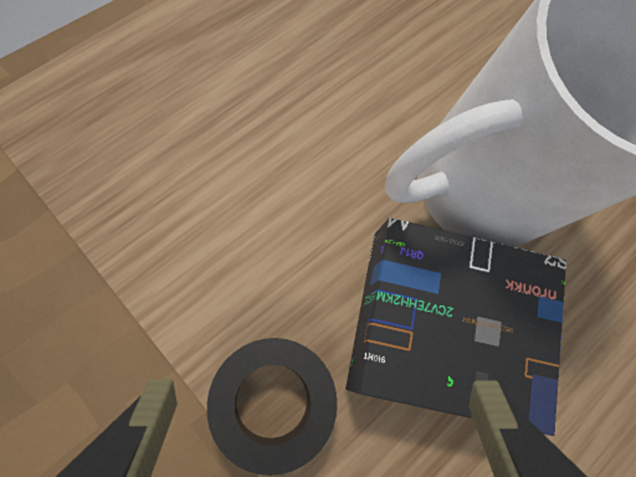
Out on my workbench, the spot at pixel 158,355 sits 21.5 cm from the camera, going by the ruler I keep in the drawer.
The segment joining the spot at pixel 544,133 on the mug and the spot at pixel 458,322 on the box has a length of 8.7 cm.
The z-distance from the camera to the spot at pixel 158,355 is 21.5 cm.
